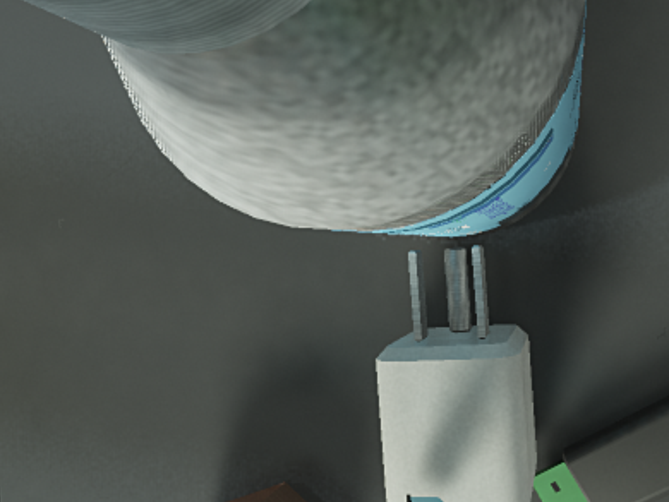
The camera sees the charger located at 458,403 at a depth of 0.124 m.
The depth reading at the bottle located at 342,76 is 0.054 m.
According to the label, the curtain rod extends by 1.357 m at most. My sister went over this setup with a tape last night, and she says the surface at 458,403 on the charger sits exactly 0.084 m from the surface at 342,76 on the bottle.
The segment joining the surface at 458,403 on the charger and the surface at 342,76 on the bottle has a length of 0.084 m.
